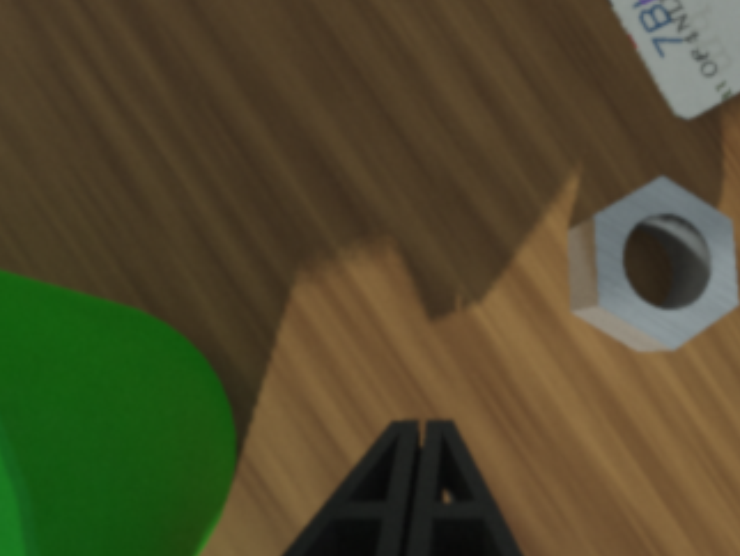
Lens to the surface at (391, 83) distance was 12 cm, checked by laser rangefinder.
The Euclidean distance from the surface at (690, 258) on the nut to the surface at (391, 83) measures 6.2 cm.
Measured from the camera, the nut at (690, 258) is 11.1 cm away.
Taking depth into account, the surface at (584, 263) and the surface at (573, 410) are 2.7 cm apart.
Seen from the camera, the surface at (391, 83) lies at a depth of 12 cm.
